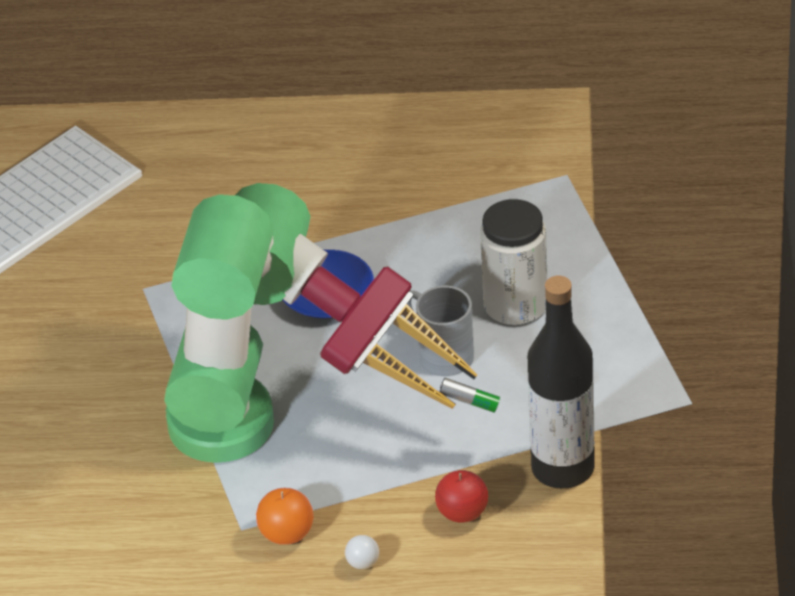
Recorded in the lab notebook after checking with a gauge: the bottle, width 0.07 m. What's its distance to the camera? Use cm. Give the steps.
Real size = 7.0 cm (your figure)
Edges: (528, 382), (593, 381)
Size in pixels = √((593 − 528)² + (382 − 381)²) = 65 px
Focal length ≈ 3530 px
Distance from the camera = focal length × real size ÷ size in pixels = 3530 × 7.0 ÷ 65 = 380.2 cm
